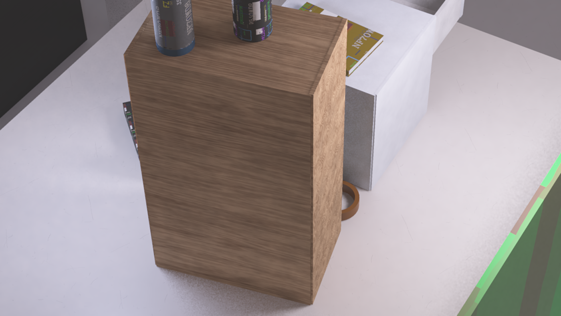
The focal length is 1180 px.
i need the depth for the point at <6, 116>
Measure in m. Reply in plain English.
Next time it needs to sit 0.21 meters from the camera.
3.77 meters or so.
